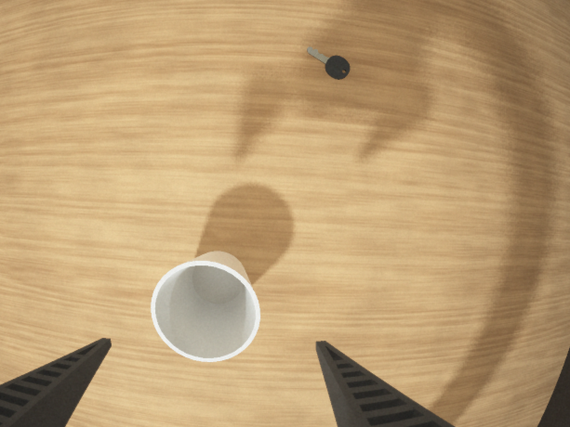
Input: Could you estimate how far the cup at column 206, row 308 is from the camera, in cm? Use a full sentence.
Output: Along the camera's viewing axis, the cup at column 206, row 308 is 28 cm out.
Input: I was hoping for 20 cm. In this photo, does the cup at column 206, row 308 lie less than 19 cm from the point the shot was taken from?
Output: No.
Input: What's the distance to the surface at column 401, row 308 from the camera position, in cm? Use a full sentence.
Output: The camera is separated from the surface at column 401, row 308 by 31 cm.
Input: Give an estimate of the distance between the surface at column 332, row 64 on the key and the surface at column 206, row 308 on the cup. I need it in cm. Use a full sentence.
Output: In the real scene, the surface at column 332, row 64 on the key and the surface at column 206, row 308 on the cup are separated by 25 cm, point to point.
